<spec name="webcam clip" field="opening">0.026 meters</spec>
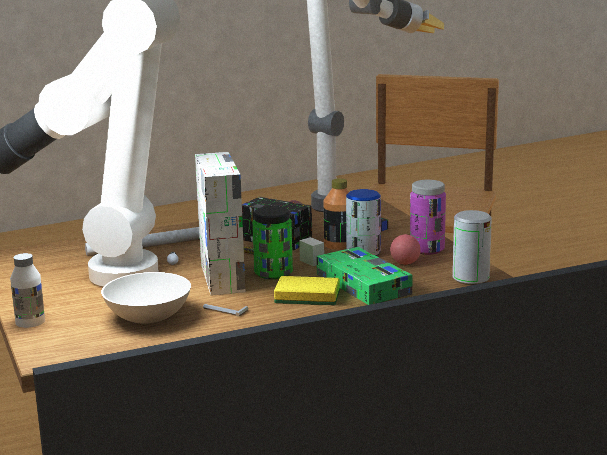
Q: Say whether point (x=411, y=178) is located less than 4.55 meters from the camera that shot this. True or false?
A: false
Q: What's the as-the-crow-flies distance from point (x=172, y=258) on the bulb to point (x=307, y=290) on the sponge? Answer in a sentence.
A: The straight-line distance between point (x=172, y=258) on the bulb and point (x=307, y=290) on the sponge is 0.32 meters.
